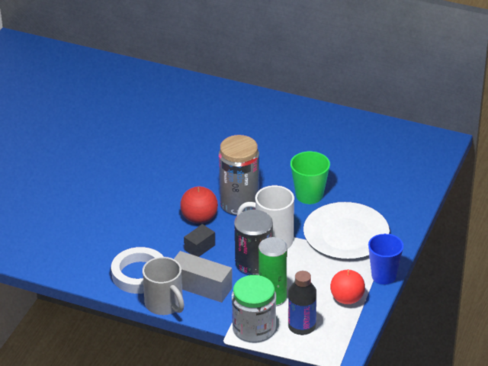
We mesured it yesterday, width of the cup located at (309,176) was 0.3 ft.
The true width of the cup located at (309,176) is 0.3 ft.
